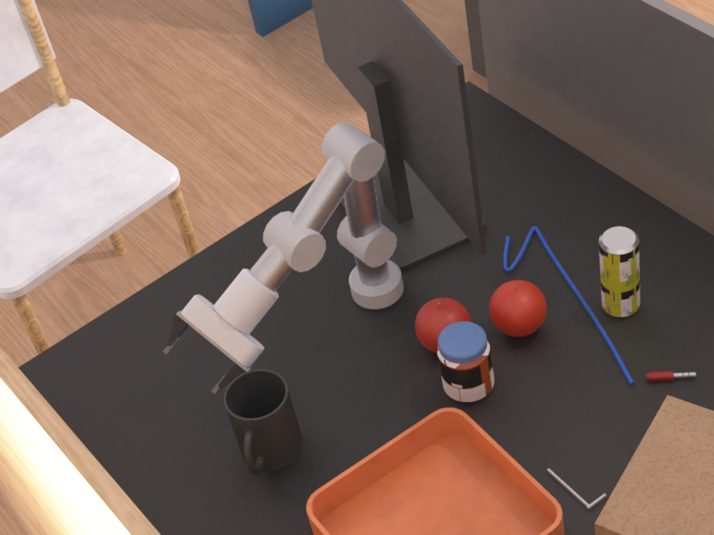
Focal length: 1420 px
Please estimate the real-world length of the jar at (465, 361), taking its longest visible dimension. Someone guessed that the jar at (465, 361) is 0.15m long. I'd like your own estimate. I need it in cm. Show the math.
Distance ~ 190.6 cm
Opposite edges: (458, 322), (472, 401)
Span in the image = sqrt((472 - 458)**2 + (401 - 322)**2) = 80 px
Actual span = distance * span in the image / focal length = 190.6 * 80 / 1420 = 10.7 cm
